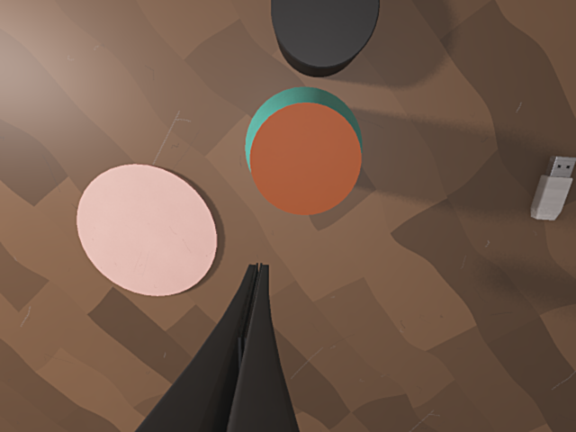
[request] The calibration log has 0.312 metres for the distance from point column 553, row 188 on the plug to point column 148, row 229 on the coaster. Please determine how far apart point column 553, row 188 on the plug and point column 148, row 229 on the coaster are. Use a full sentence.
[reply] Taking depth into account, point column 553, row 188 on the plug and point column 148, row 229 on the coaster are 0.312 metres apart.
